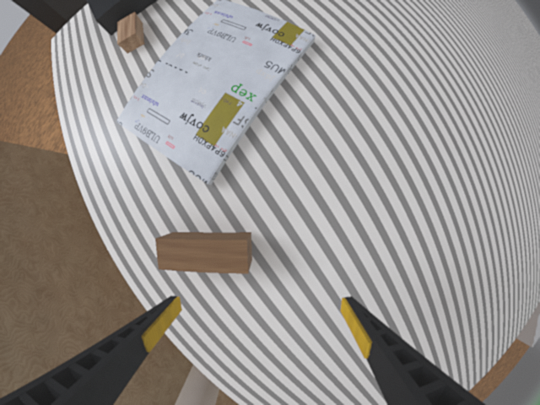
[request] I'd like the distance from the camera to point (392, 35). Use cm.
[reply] 20.9 cm
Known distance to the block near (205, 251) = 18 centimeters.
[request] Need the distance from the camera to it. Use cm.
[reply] 18 cm
